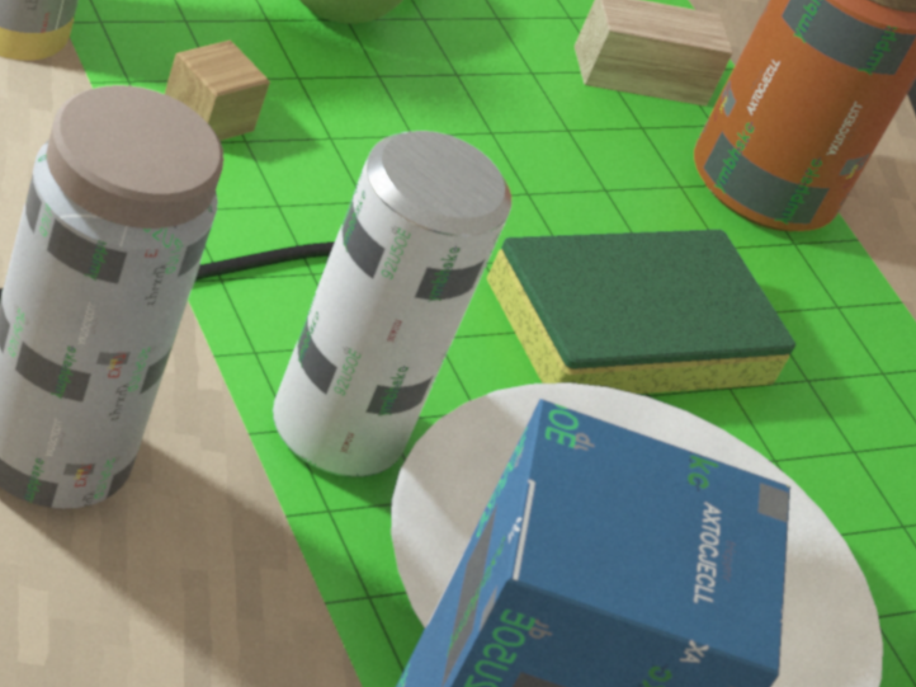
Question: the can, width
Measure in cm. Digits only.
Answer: 5.1

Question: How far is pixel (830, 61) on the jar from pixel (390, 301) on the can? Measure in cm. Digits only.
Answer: 29

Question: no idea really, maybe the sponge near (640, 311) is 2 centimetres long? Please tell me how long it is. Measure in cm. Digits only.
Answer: 11.7

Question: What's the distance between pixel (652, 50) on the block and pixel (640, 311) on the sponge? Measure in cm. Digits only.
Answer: 18.8

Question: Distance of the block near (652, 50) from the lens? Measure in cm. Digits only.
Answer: 108.8

